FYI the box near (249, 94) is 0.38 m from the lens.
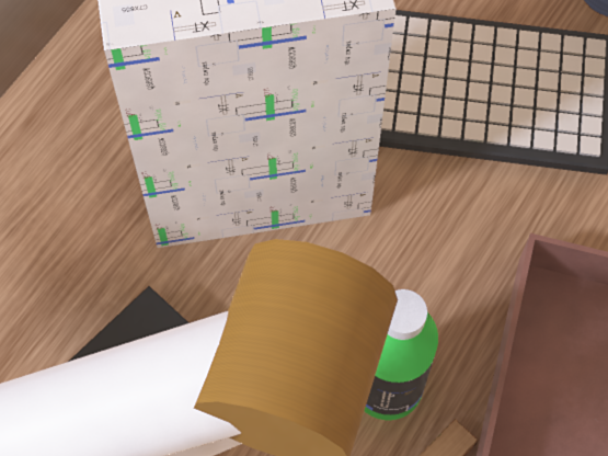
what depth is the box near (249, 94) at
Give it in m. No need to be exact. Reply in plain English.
No need to estimate: it's 0.38 m.
